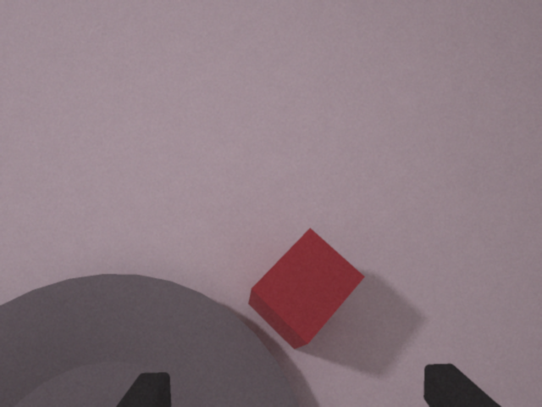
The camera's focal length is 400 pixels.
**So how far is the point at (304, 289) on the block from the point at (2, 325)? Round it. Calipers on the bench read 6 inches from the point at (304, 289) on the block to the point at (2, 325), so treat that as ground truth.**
6 inches

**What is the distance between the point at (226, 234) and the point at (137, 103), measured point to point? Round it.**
~4 inches

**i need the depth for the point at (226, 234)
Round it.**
~10 inches

